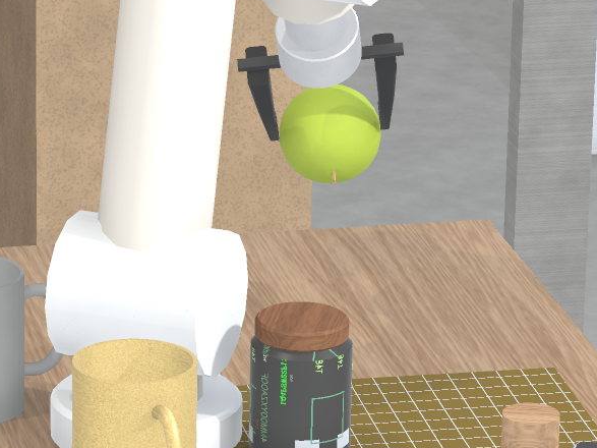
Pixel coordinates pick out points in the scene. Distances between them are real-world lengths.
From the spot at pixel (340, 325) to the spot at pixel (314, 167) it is 0.4 m.
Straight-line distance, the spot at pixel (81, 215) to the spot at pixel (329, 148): 0.4 m.
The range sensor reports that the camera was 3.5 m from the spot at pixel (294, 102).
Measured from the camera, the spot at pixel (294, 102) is 3.5 m away.
